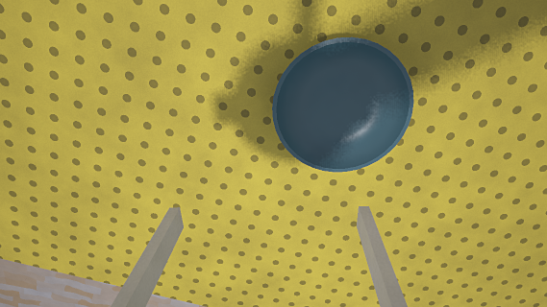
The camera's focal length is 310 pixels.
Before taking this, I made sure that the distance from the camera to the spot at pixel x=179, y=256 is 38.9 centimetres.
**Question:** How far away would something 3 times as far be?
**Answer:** 116.7 centimetres

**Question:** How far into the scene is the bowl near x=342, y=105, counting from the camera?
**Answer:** approx. 28.7 centimetres

